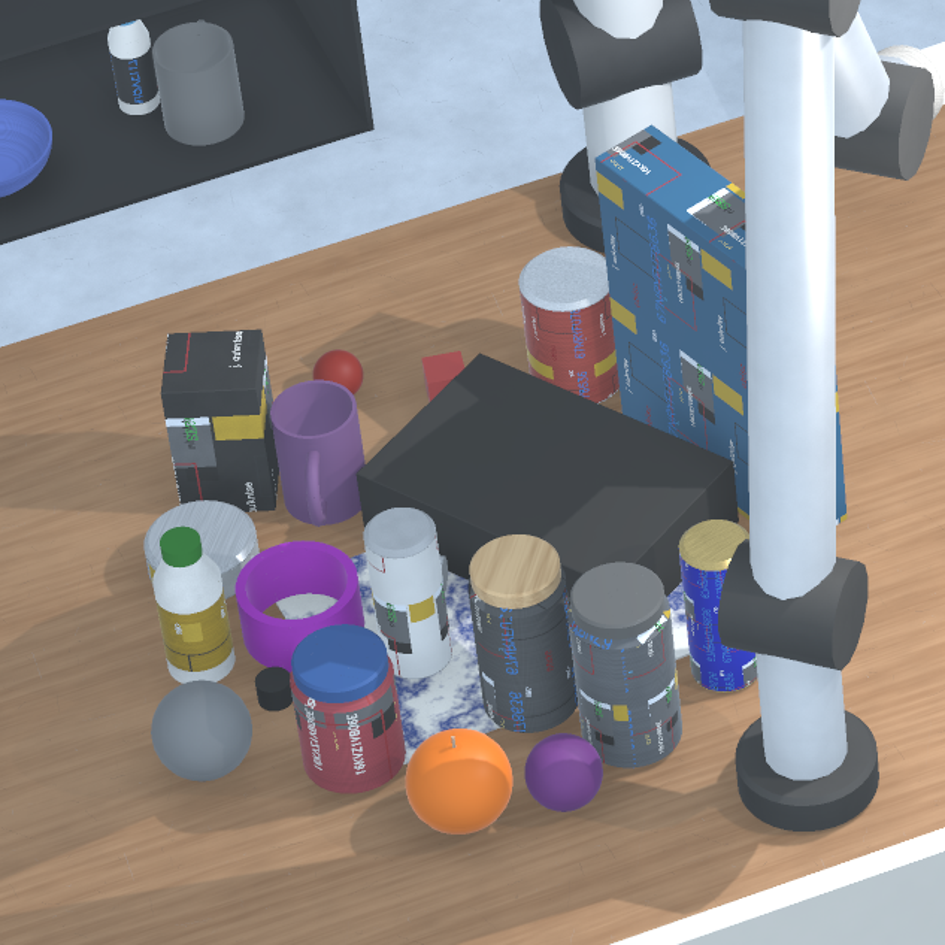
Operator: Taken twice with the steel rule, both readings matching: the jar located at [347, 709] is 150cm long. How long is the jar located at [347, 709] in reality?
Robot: I think there's been a mix-up: it looks like 12cm, not 150cm.
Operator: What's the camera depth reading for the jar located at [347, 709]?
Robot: ~434cm
